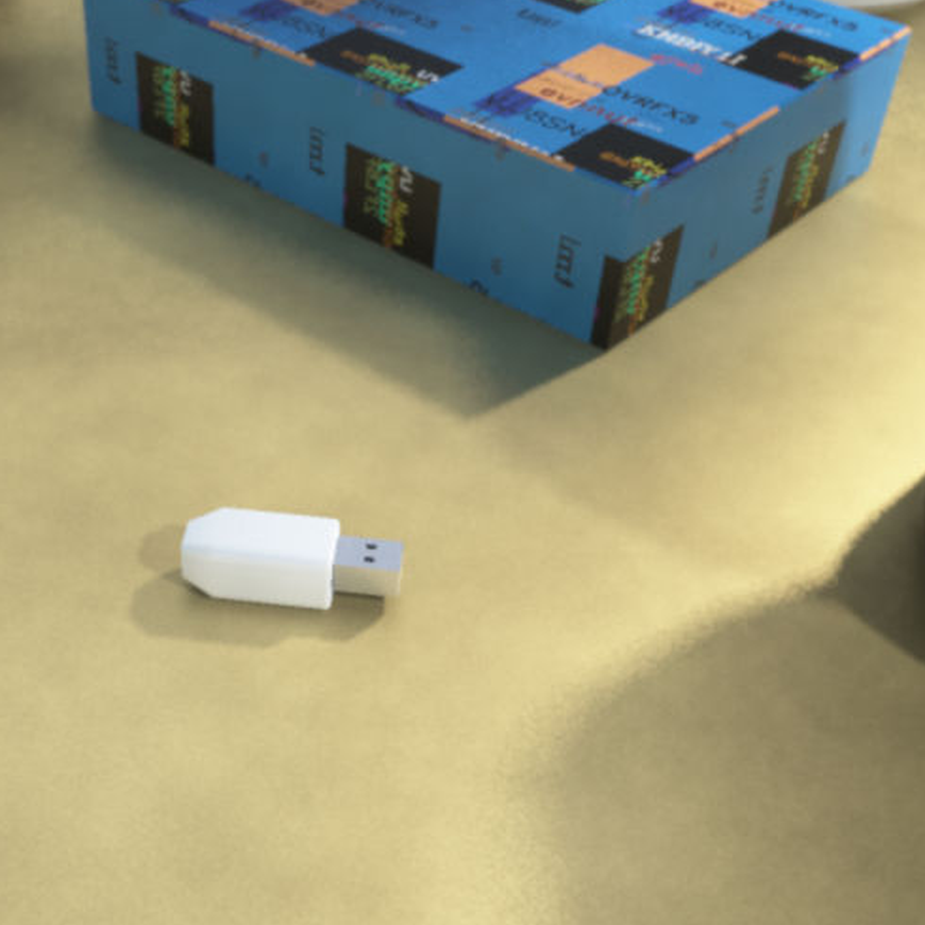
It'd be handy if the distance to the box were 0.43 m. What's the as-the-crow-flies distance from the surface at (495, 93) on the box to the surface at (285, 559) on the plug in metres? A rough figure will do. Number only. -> 0.14
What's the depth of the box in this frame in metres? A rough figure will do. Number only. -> 0.34
